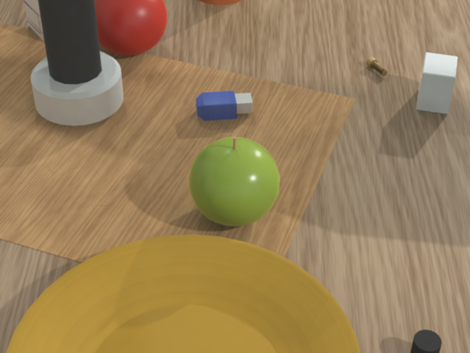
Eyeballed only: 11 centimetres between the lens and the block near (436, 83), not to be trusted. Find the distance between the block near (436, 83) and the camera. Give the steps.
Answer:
Real size ≈ 5.0 cm
Edges: (432, 111), (441, 55)
Size in pixels = √((441 − 432)² + (111 − 55)²) = 57 px
Focal length ≈ 860 px
Depth = focal length × real size / size in pixels = 860 × 5.0 / 57 = 75.4 cm
